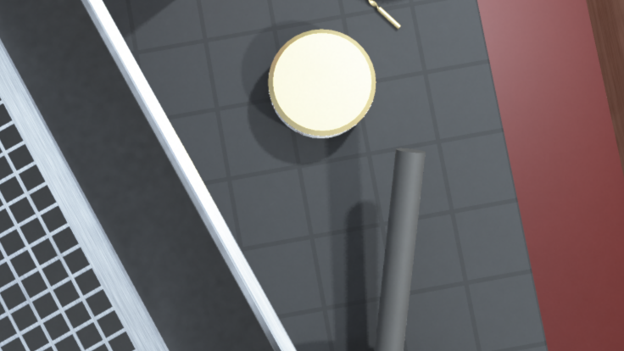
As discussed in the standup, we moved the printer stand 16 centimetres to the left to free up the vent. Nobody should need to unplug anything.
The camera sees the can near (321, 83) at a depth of 58 centimetres.
